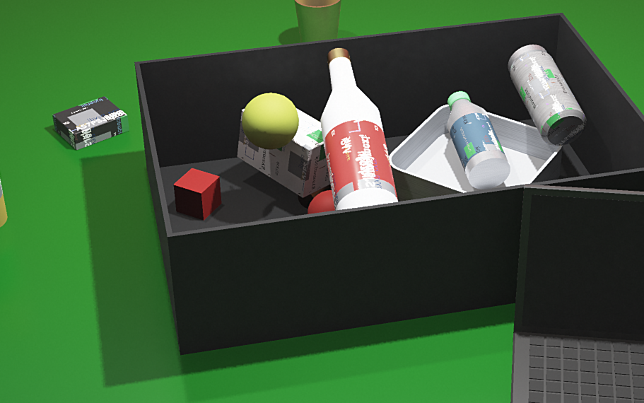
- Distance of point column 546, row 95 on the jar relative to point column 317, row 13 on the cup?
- around 0.47 m
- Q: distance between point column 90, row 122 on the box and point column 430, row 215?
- around 0.63 m
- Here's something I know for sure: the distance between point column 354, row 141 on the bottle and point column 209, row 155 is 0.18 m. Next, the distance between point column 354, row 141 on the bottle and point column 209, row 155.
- 0.18 m
